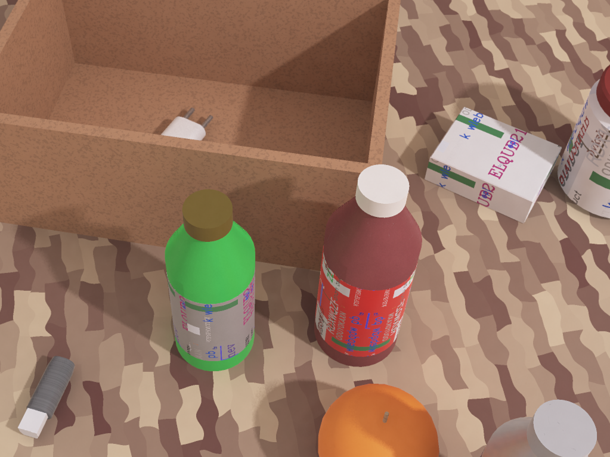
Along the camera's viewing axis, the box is 69 cm out.
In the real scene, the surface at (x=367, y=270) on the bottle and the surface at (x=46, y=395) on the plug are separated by 23.4 cm, point to point.
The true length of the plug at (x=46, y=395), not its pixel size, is 5.7 cm.
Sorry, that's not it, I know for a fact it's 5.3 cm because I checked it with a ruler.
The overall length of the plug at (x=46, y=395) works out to 5.3 cm.
